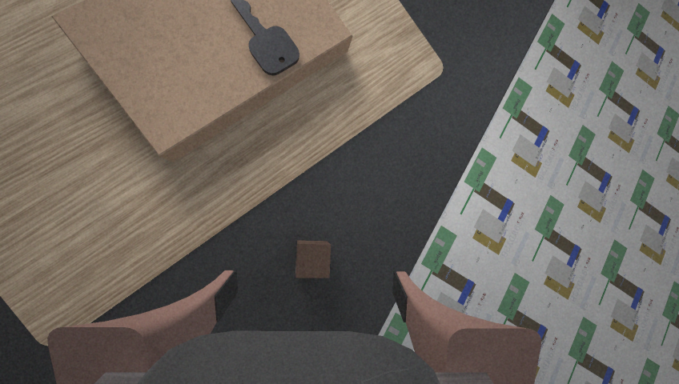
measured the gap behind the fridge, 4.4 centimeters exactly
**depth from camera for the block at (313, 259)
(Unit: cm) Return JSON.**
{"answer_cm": 17.2}

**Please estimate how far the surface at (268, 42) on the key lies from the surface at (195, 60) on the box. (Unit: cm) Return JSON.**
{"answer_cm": 4.7}

